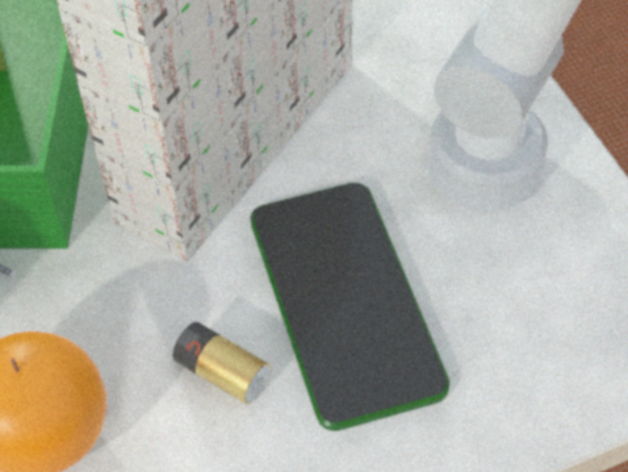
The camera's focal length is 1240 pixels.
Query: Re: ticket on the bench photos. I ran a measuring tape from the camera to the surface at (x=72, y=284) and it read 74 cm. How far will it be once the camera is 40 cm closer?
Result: Going by the figure you gave, it's 34 cm.
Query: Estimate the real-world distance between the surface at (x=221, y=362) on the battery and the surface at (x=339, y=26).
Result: Straight line: 24.2 cm.
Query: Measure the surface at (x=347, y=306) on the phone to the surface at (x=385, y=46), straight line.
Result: I get 21.8 cm.
